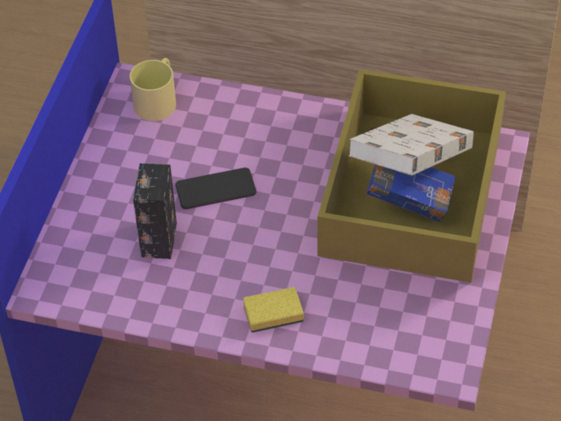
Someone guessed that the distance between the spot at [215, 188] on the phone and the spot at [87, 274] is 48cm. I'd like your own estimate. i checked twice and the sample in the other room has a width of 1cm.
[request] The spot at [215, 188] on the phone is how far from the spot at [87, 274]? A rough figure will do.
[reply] 32cm
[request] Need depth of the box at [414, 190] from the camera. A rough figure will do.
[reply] 295cm
